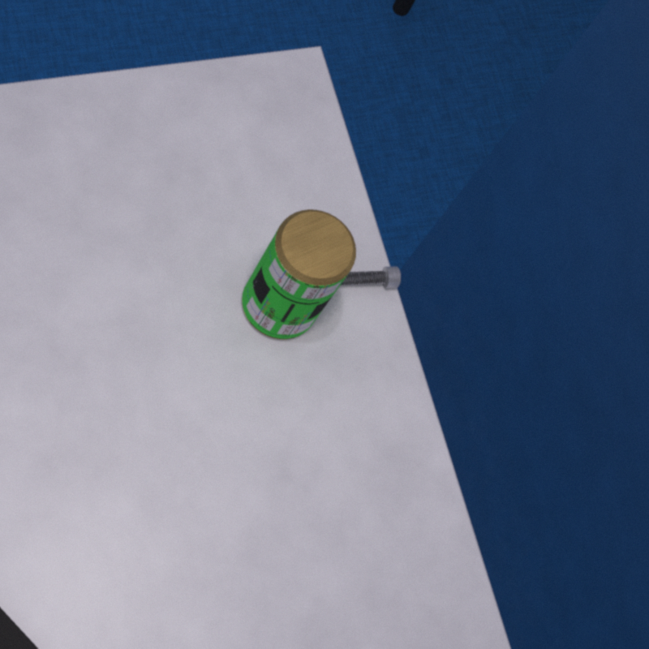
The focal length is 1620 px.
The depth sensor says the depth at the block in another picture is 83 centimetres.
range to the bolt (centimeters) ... 140
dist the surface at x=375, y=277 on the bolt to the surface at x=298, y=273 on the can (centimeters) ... 16
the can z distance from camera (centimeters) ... 126
